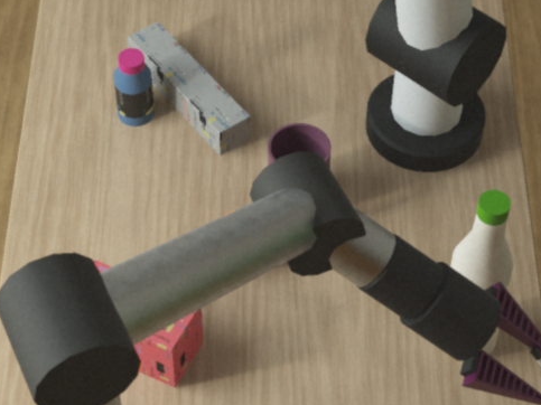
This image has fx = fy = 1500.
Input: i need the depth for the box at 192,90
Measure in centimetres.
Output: 175 centimeters or so.
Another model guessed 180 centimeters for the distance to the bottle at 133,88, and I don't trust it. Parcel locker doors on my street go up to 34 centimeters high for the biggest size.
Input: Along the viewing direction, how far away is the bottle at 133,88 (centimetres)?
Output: Roughly 172 centimeters from the viewpoint.
